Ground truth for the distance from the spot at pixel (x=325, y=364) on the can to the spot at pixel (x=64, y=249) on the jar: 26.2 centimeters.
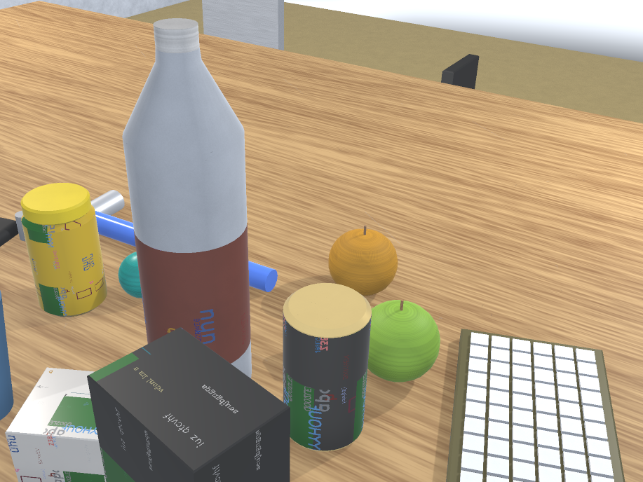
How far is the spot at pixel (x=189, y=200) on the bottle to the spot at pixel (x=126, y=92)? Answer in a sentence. The segment joining the spot at pixel (x=189, y=200) on the bottle and the spot at pixel (x=126, y=92) has a length of 74.8 centimeters.
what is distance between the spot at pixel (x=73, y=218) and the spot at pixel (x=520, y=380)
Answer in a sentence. The distance from the spot at pixel (x=73, y=218) to the spot at pixel (x=520, y=380) is 37.9 centimeters.
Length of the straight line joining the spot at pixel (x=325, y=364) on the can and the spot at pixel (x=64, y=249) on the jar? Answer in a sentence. Measured in 3D, the distance from the spot at pixel (x=325, y=364) on the can to the spot at pixel (x=64, y=249) on the jar is 26.2 centimeters.
